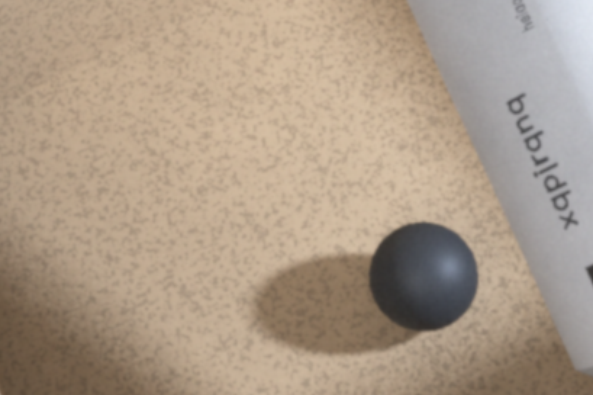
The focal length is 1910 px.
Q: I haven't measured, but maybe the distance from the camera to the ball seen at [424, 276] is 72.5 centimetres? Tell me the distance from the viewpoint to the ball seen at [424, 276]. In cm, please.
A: around 67.7 centimetres
